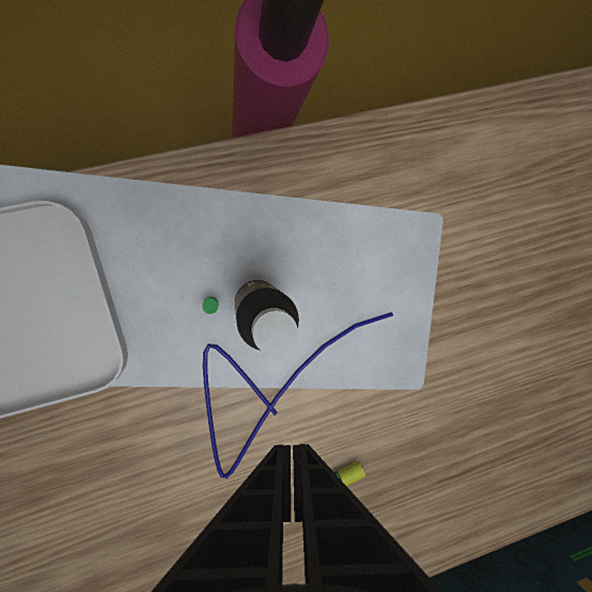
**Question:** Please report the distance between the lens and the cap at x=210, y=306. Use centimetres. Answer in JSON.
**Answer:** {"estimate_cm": 36.4}

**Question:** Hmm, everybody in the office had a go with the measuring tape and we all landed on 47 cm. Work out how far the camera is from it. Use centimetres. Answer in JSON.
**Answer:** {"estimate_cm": 47}

